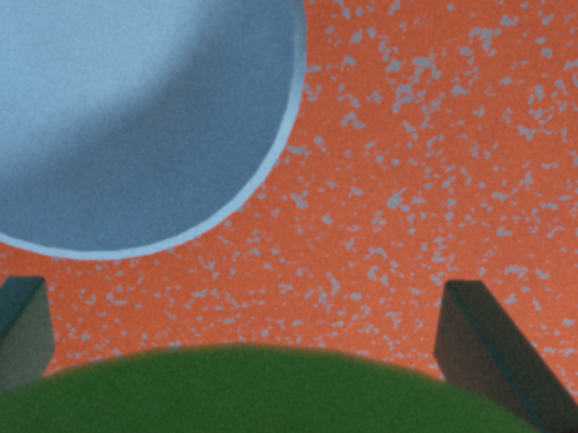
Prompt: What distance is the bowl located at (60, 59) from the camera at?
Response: 18.9 centimetres

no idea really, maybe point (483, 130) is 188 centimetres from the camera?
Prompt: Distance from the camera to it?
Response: 21 centimetres

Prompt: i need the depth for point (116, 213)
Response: 19.2 centimetres

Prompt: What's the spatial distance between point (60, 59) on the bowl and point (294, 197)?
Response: 9.4 centimetres

